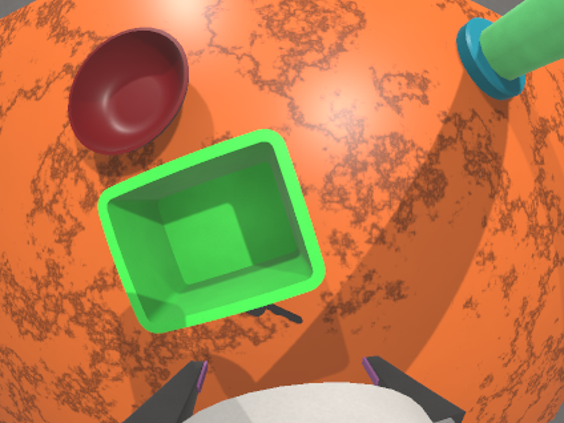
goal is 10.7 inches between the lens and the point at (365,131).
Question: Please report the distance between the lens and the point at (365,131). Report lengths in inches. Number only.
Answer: 8.1

